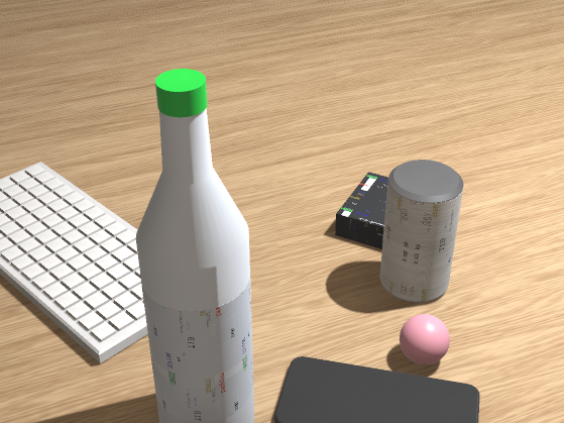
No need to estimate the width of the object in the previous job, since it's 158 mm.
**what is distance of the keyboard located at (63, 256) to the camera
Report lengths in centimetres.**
approx. 81.6cm

